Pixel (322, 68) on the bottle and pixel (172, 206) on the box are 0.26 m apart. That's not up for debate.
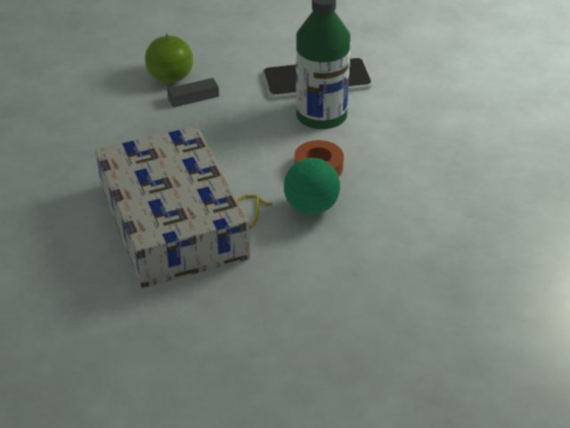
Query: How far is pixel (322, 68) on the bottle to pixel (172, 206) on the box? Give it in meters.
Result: 0.26 m
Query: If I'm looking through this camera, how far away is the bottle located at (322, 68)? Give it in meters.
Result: 1.26 m
